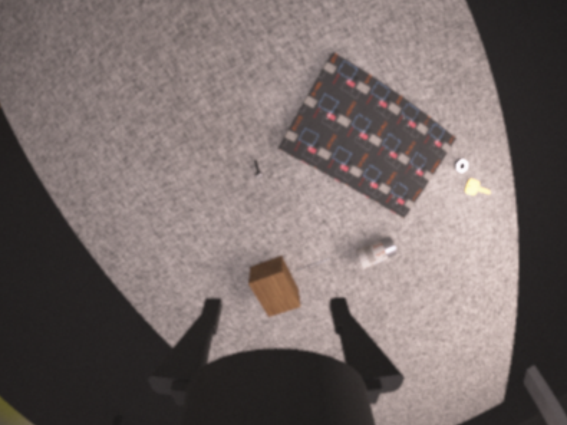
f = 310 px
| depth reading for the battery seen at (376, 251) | 464 millimetres |
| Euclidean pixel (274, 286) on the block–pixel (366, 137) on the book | 261 millimetres |
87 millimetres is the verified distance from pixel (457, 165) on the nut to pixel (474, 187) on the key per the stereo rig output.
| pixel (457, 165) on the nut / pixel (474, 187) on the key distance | 87 millimetres |
